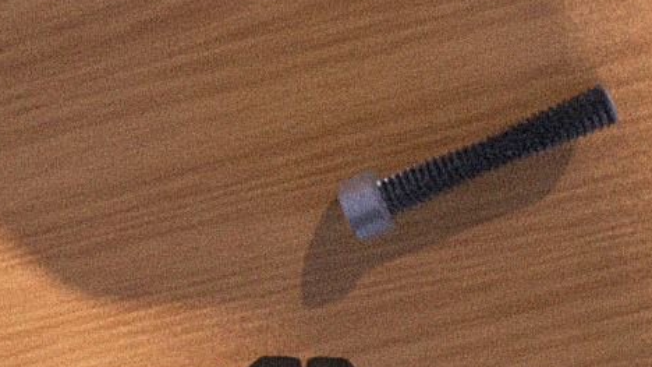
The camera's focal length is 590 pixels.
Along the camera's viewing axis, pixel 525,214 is 4.6 inches out.
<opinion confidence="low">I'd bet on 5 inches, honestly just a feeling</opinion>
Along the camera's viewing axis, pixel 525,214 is 4.6 inches out.
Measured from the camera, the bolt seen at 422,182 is 4.2 inches away.
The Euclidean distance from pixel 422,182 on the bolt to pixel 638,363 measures 3 inches.
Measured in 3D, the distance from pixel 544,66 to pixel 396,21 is 1.1 inches.
